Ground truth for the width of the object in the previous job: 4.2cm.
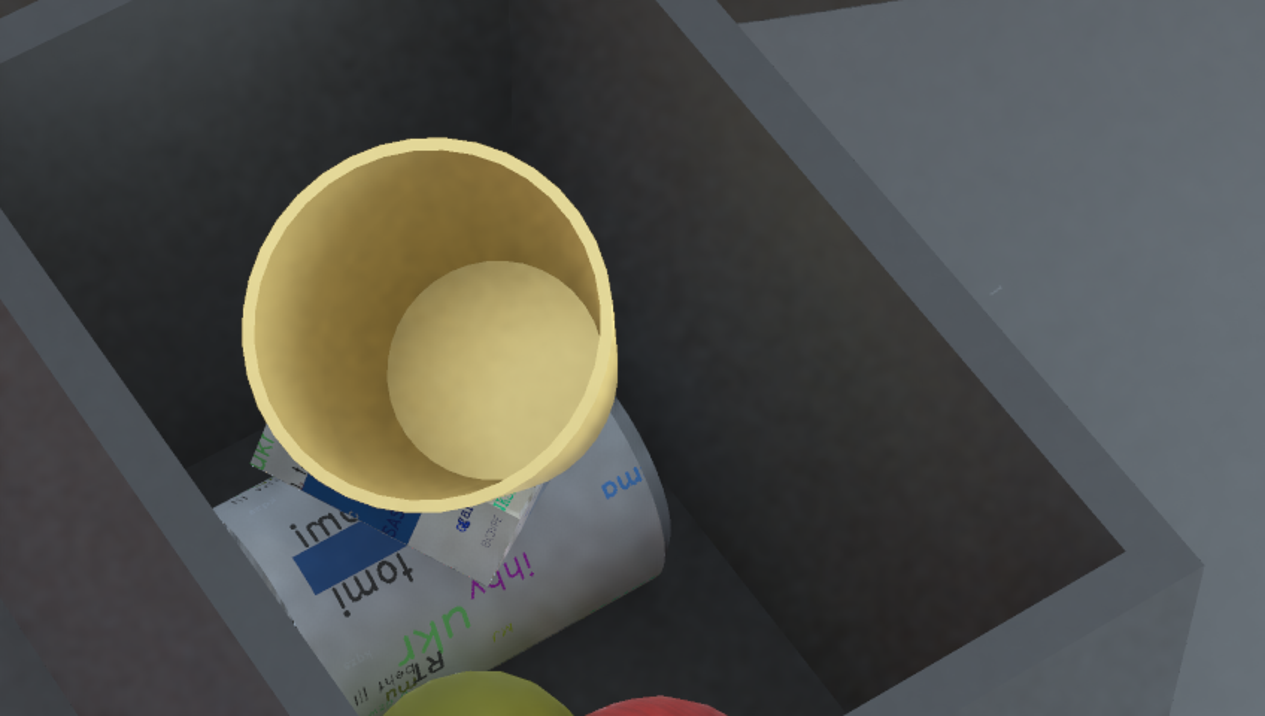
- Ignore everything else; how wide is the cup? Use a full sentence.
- The cup measures 9cm across.
